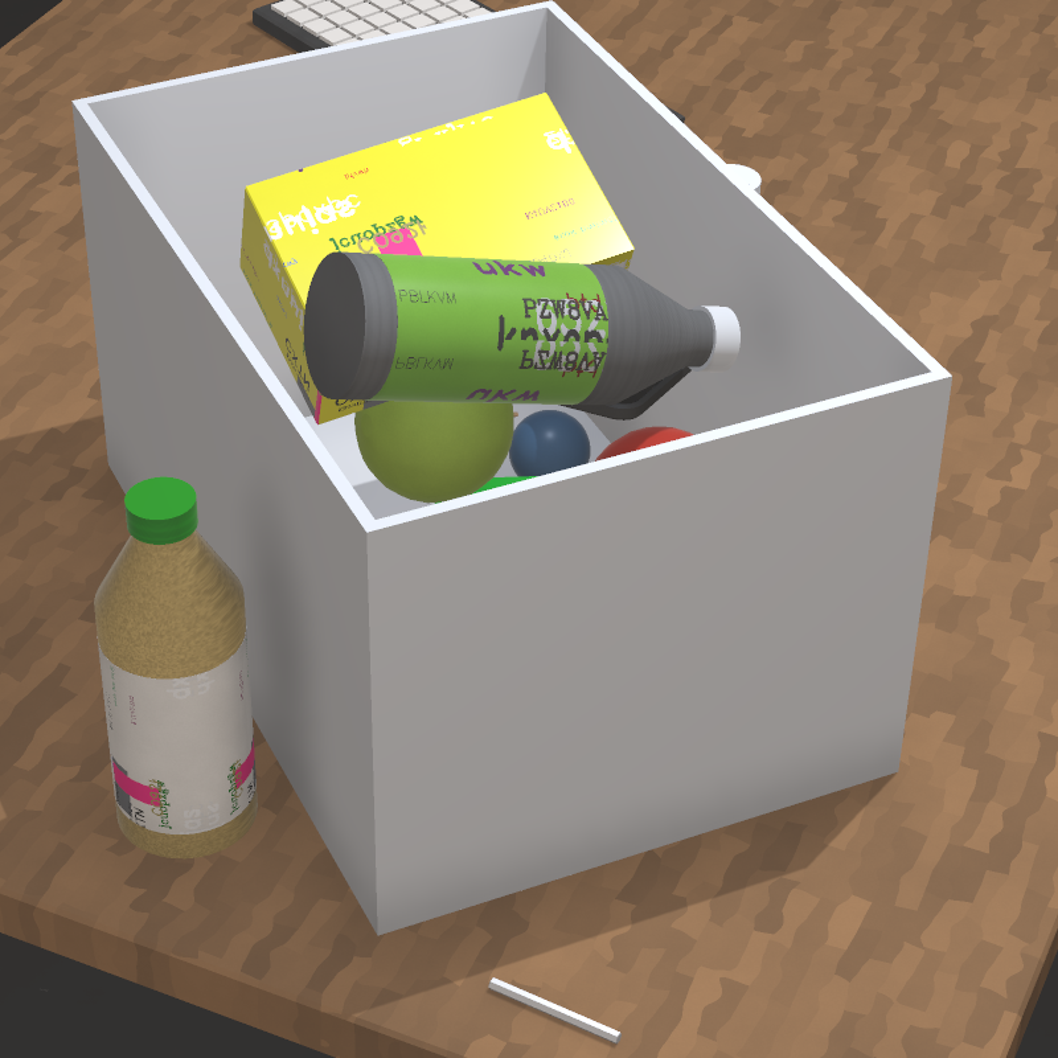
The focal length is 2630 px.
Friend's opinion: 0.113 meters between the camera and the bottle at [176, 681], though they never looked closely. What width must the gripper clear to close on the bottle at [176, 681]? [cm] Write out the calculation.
Depth: about 112.9 cm
Endpoints: (101, 673), (248, 662)
Size in pixels = sqrt((248 - 101)^2 + (673 - 662)^2) = 147 px
Actual size = depth * size in pixels / focal length = 112.9 * 147 / 2630 = 6.3 cm
